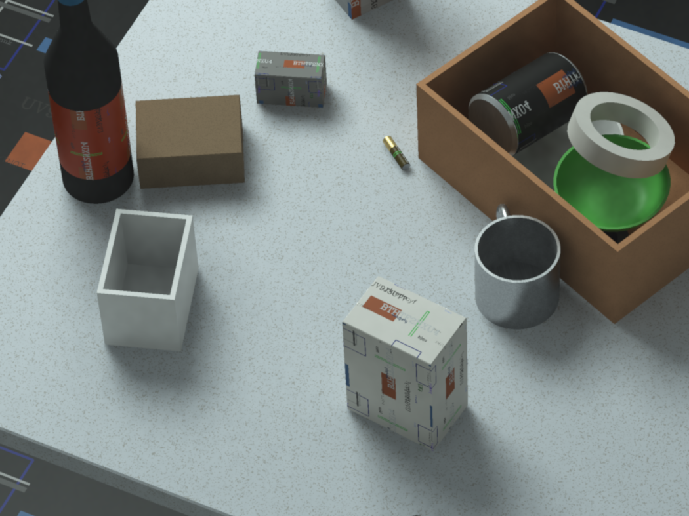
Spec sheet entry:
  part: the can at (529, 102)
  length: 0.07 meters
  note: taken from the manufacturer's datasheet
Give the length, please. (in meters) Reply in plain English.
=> The overall length of the can at (529, 102) works out to 0.07 meters.
